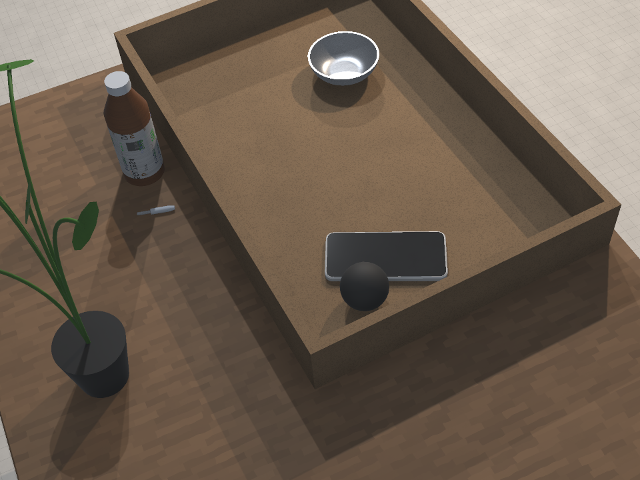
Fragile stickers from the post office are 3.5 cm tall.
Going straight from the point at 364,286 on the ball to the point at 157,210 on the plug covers 31 cm.
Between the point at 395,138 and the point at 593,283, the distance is 32.7 cm.
